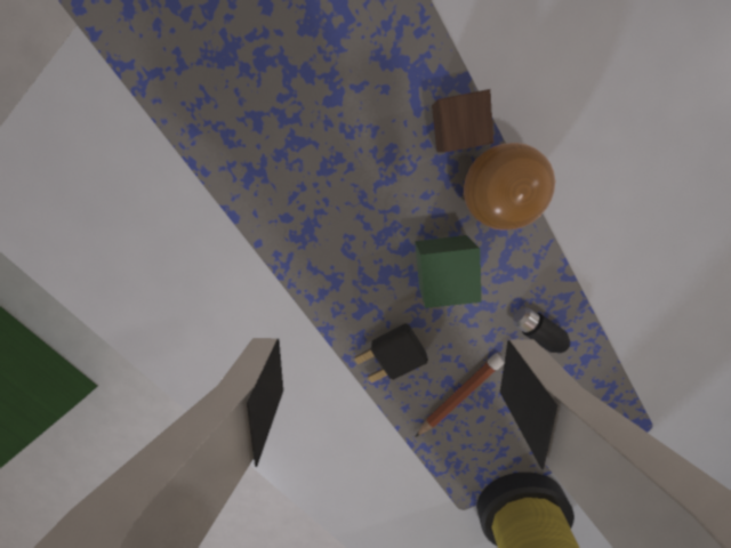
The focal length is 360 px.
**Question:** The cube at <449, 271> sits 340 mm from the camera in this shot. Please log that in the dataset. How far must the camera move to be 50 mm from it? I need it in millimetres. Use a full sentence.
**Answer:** Going by the figure you gave, it's 290 mm.

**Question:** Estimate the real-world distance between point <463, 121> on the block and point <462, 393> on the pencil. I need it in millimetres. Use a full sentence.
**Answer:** The 3D distance between point <463, 121> on the block and point <462, 393> on the pencil comes to 306 mm.

